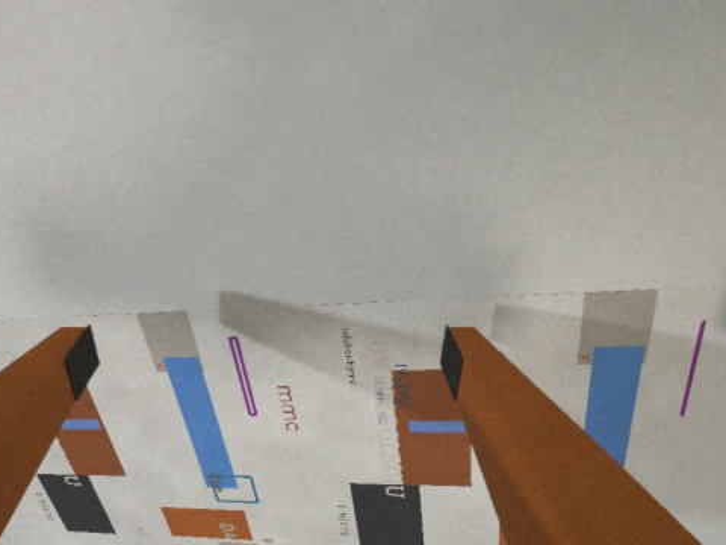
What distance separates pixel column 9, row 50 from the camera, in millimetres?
130 mm
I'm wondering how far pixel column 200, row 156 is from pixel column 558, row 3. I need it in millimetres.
99 mm
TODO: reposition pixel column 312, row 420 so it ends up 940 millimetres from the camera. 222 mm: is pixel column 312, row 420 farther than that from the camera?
no
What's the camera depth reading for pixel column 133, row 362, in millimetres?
178 mm
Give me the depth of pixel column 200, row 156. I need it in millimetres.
140 mm
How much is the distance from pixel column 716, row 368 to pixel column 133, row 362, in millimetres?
193 mm
